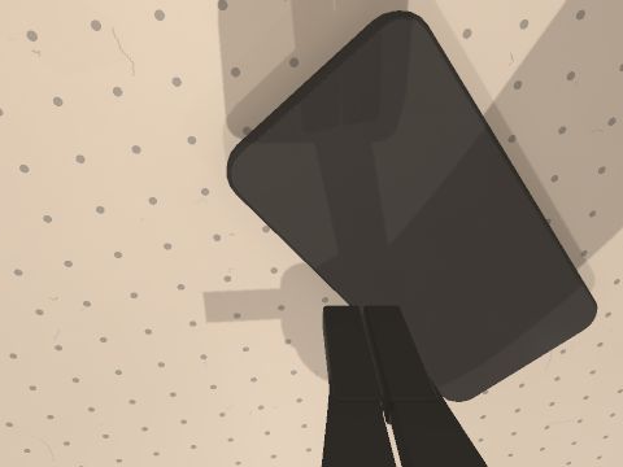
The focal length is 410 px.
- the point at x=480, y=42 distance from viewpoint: 12.2 centimeters.
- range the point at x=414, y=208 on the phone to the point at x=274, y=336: 7.2 centimeters.
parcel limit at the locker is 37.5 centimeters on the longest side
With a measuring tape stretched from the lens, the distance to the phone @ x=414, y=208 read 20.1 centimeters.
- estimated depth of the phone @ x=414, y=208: 20.1 centimeters.
